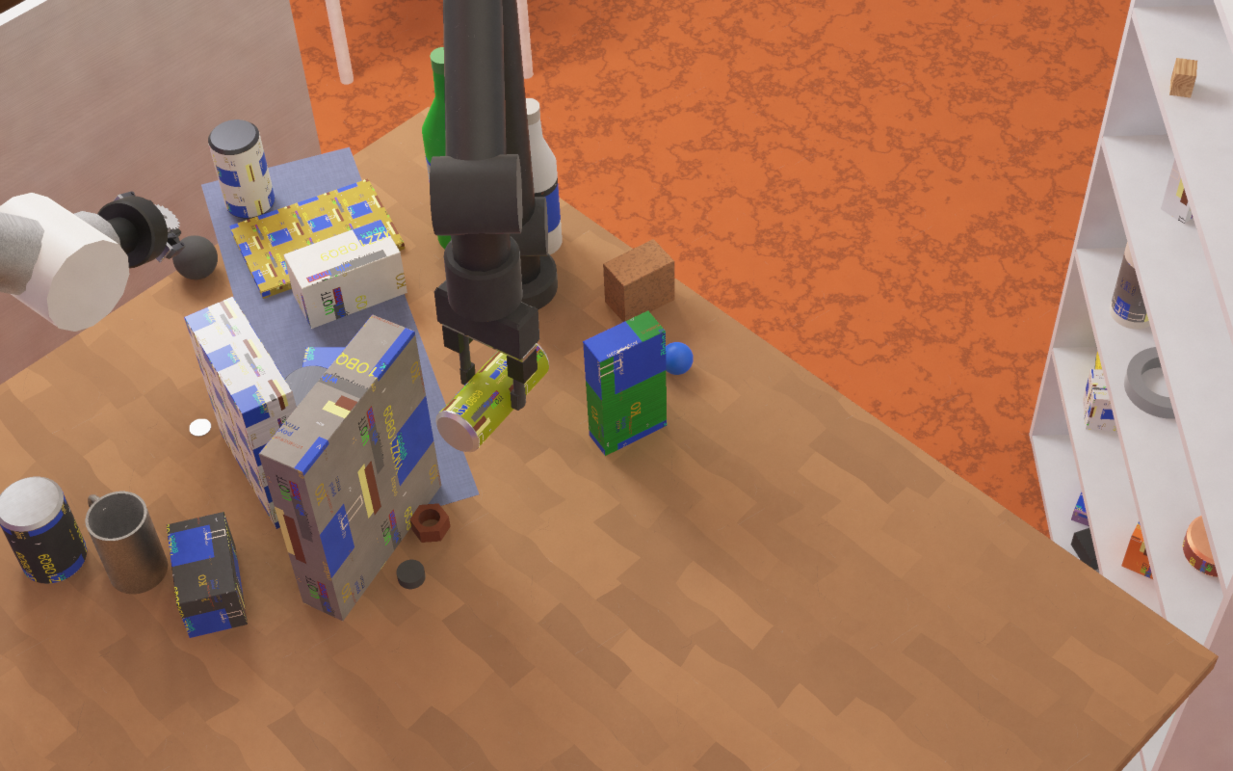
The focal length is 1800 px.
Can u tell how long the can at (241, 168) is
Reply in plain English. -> About 0.4 ft, I think.
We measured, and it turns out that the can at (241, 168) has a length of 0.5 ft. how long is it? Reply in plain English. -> That's given as 0.5 ft.
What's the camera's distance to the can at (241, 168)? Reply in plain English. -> Depth: 8.7 ft.
